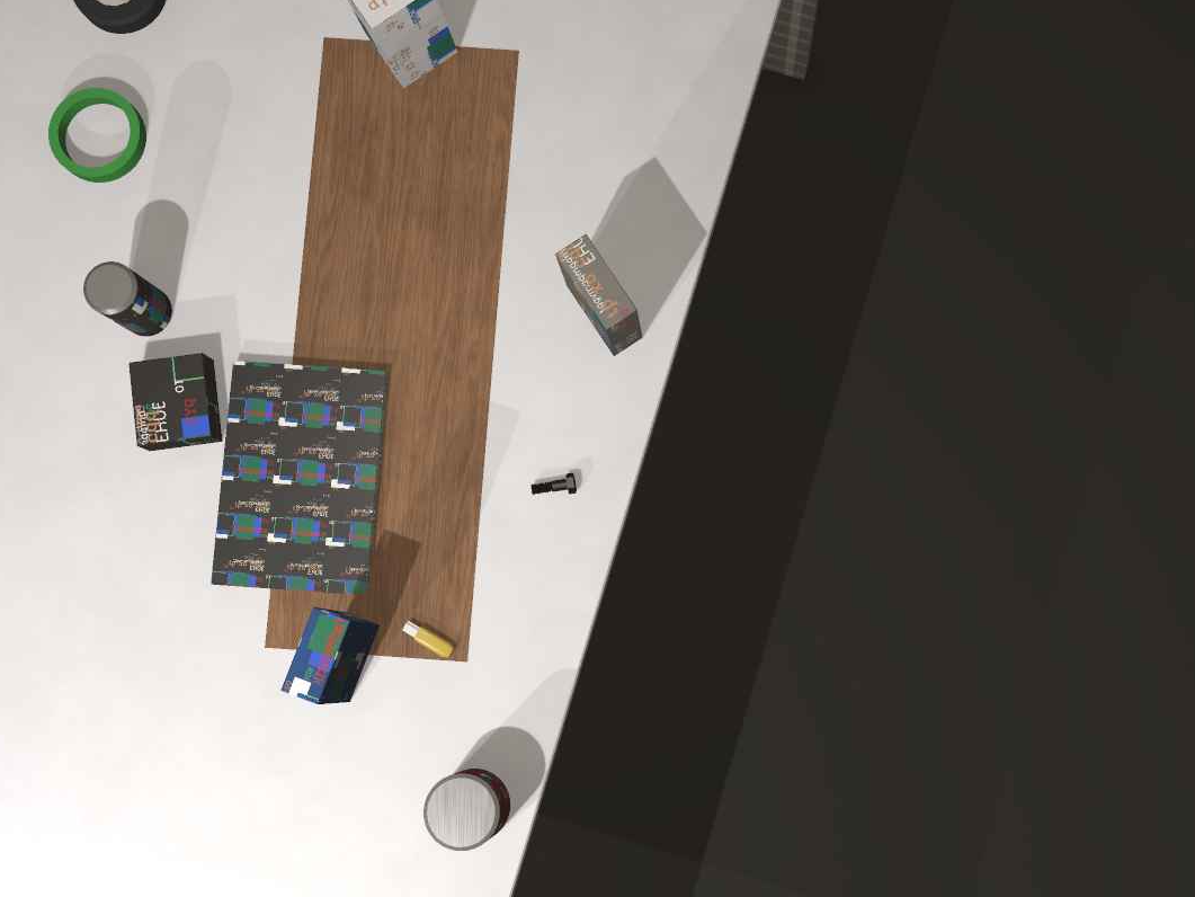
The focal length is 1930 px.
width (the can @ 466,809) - 0.08 m
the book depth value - 2 m
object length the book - 0.23 m
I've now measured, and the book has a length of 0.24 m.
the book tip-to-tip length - 0.24 m
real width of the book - 0.17 m
